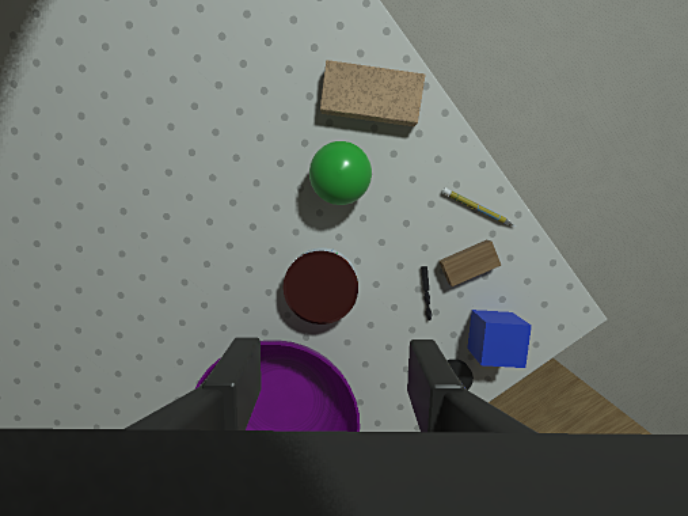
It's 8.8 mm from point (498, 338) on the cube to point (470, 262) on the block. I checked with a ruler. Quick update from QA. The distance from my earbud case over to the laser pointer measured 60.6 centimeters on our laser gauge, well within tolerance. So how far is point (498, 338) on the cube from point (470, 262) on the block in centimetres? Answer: About 8.8 centimeters, going by the photo. Is 8.8 mm a typo?
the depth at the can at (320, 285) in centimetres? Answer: About 42.5 centimeters
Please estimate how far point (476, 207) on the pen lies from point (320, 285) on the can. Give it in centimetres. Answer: About 19.9 centimeters
